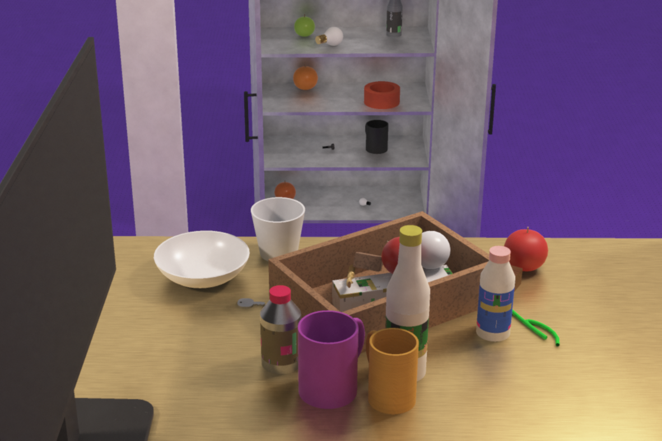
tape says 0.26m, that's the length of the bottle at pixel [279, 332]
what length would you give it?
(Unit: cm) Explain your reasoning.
True span ≈ 26.0 cm (as stated)
No estimate is needed, so the answer is 26.0 cm.
